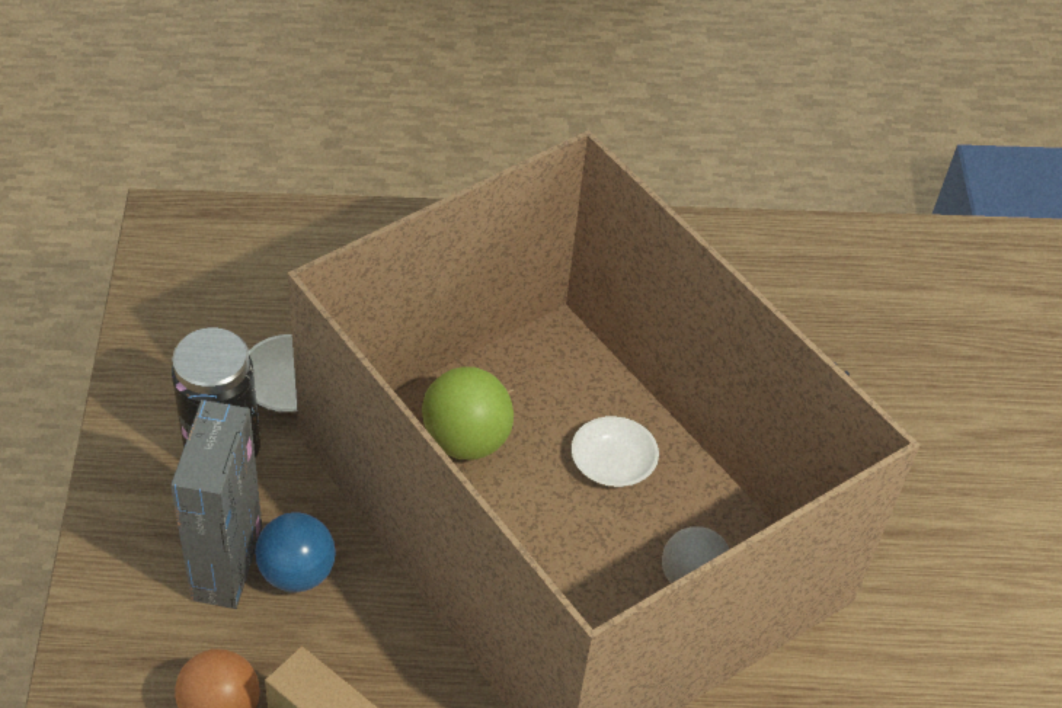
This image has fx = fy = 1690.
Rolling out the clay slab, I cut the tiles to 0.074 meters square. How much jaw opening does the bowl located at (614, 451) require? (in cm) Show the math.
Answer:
Distance ≈ 149.3 cm
Endpoints: (572, 452), (658, 452)
Span in pixels = 658 - 572 = 86 px
Physical span = distance · span in pixels / focal length = 149.3 · 86 / 1690 = 7.6 cm
